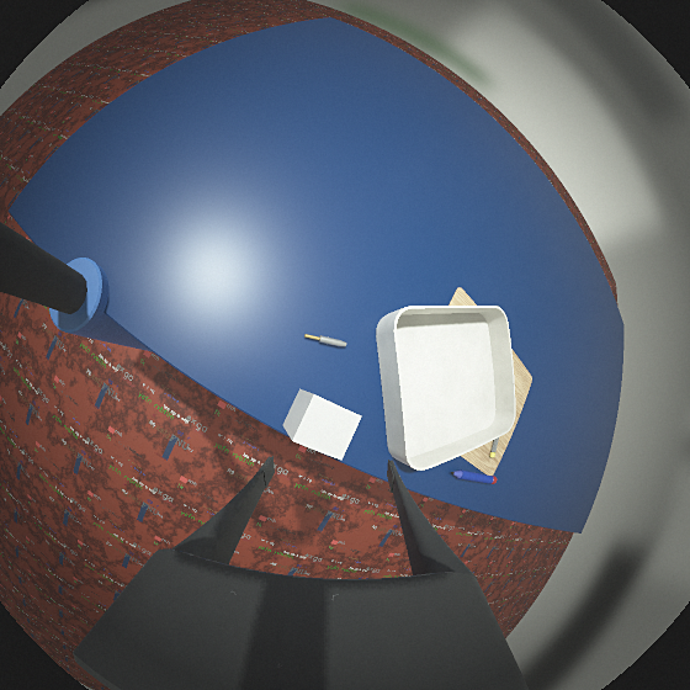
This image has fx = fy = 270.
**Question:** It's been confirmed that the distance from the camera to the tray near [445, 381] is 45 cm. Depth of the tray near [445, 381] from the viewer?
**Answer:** 45 cm

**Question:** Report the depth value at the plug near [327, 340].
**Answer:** 38 cm

